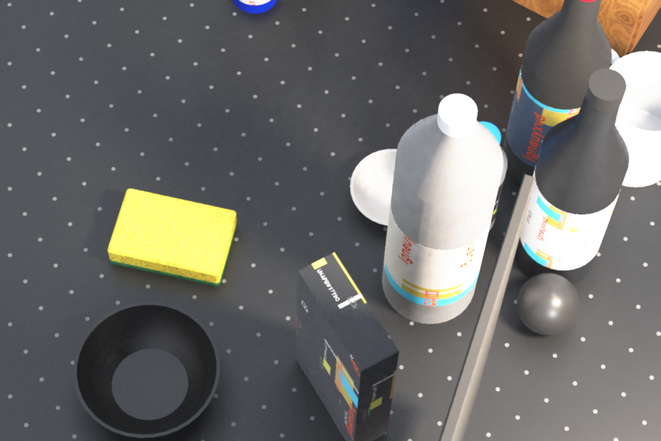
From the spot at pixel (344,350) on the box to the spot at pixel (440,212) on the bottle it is 14 cm.
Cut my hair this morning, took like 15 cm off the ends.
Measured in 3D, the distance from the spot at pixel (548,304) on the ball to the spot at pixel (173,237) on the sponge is 35 cm.
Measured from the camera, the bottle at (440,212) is 136 cm away.
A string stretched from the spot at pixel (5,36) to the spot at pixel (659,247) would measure 68 cm.
